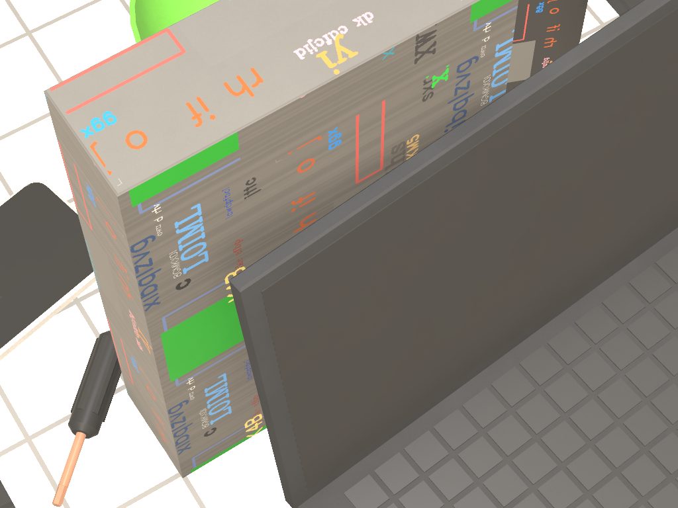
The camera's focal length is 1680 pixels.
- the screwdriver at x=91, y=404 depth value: 0.84 metres.
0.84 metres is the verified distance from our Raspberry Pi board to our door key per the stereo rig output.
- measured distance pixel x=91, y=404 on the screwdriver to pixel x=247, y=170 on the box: 0.24 metres.
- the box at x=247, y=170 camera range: 0.64 metres.
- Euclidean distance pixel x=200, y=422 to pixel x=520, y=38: 0.24 metres.
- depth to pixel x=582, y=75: 0.73 metres.
